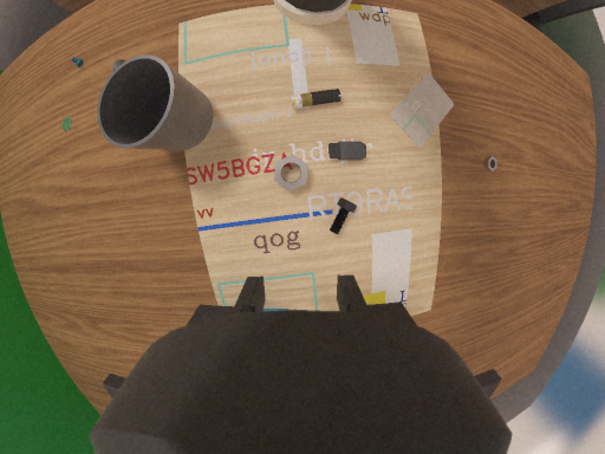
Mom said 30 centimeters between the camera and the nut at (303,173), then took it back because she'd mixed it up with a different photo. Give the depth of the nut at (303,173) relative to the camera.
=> 23 centimeters.
